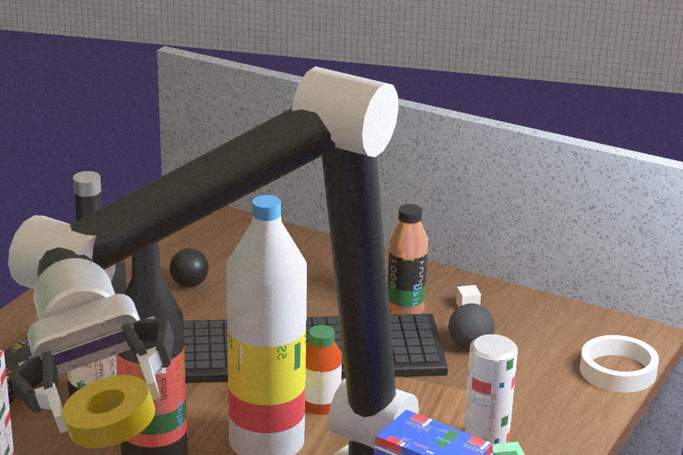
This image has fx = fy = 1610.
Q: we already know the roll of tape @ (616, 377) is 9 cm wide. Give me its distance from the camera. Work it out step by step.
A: Real size = 9.0 cm (given)
Endpoints: (581, 359), (657, 368)
Size in pixels = √((657 − 581)² + (368 − 359)²) = 77 px
Depth = focal length × real size ÷ size in pixels = 1610 × 9.0 ÷ 77 = 188.2 cm
